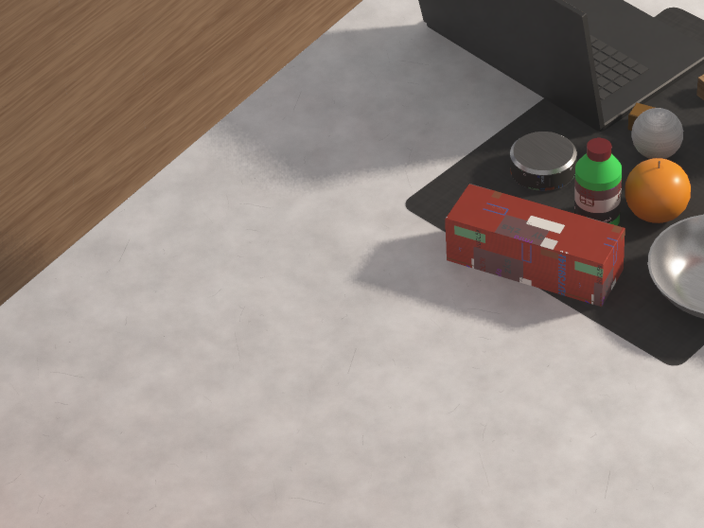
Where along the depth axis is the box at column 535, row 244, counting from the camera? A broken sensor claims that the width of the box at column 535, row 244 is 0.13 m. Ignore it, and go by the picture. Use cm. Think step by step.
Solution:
Physical size: about 9.6 cm
Edge pixels: (523, 282), (545, 205)
Size in pixels = sqrt((545 - 523)^2 + (282 - 205)^2) = 80 px
Focal length: about 2040 px
Distance = focal length * physical size / size in pixels = 2040 * 9.6 / 80 = 244.8 cm
